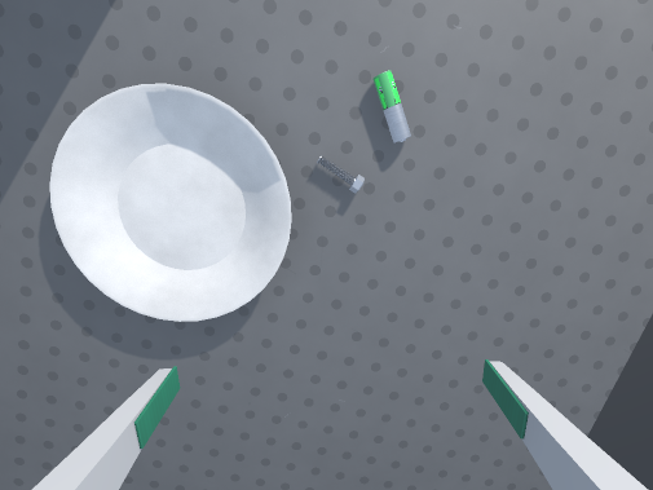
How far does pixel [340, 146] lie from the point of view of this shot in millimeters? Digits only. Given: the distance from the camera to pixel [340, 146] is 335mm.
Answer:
335
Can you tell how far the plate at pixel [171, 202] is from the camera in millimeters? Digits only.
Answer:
339
